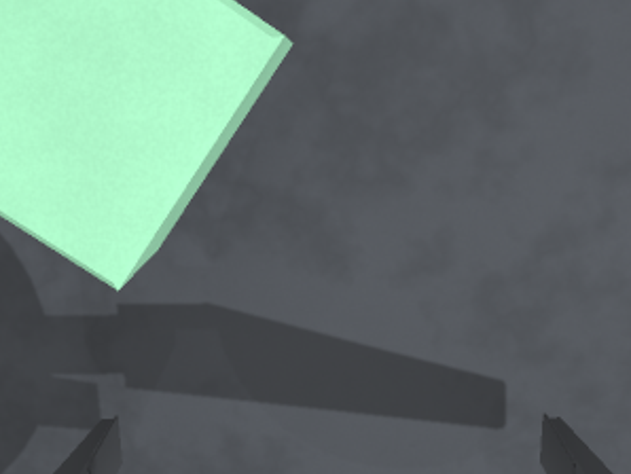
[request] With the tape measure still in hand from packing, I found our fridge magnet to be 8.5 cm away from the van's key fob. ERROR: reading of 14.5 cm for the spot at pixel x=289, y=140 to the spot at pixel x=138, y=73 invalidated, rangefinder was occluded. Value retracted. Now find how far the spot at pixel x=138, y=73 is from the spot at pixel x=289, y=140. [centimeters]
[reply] around 4 cm
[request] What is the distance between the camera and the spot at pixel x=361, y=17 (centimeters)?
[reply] around 13 cm
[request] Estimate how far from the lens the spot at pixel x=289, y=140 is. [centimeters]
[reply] around 13.6 cm
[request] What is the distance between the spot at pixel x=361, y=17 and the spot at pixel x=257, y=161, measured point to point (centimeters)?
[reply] around 3.7 cm
